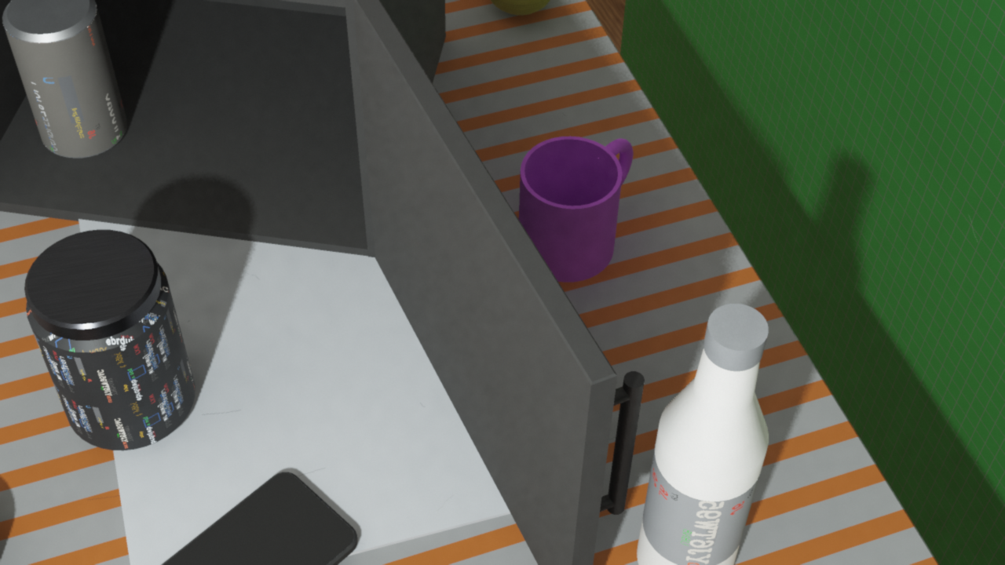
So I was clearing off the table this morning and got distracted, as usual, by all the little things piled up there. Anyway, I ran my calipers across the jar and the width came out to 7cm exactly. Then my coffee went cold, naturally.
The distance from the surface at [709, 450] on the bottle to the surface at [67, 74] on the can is 47cm.
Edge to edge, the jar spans 7cm.
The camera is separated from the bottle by 62cm.
